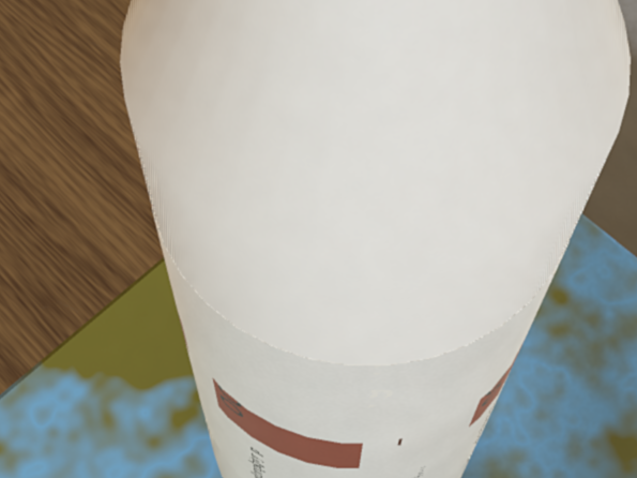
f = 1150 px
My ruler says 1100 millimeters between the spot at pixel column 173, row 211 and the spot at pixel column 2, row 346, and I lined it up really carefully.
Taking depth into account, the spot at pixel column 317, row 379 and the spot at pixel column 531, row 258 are 47 millimeters apart.
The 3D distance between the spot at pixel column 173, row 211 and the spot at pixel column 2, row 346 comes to 1100 millimeters.
